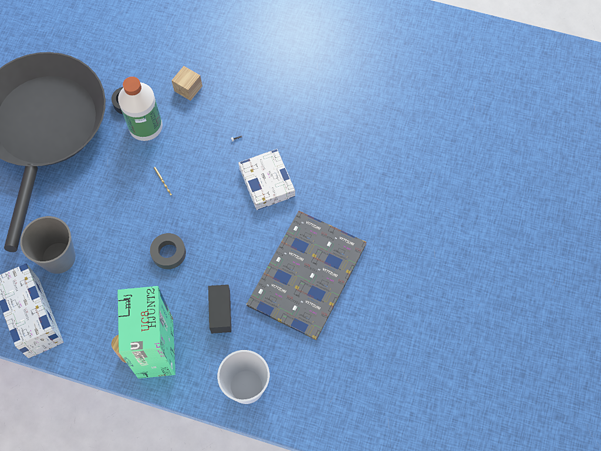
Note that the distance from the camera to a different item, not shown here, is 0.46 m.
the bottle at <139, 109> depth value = 1.6 m.
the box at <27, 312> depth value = 1.5 m.
